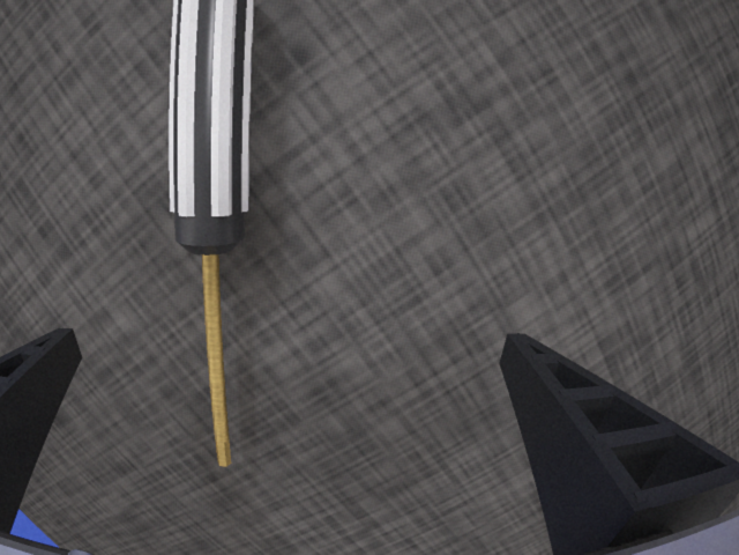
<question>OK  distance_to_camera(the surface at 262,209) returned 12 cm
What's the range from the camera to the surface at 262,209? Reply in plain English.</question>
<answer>The distance from the camera to the surface at 262,209 is 12 cm.</answer>
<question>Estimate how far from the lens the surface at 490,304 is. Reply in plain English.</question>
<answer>The z-distance from the camera to the surface at 490,304 is 13 cm.</answer>
